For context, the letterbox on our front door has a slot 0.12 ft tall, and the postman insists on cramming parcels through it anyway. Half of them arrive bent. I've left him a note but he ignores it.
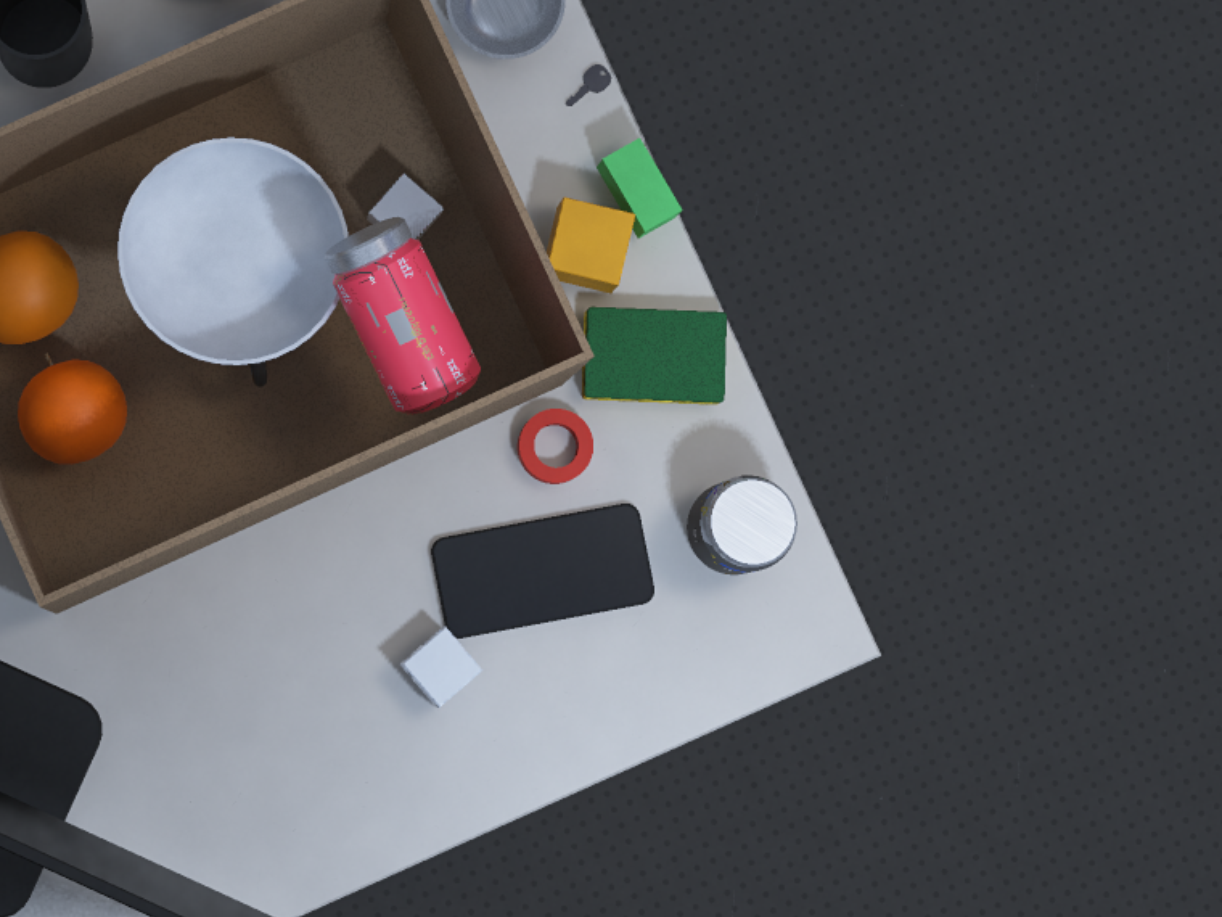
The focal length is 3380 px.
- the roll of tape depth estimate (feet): 7.9
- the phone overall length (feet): 0.5
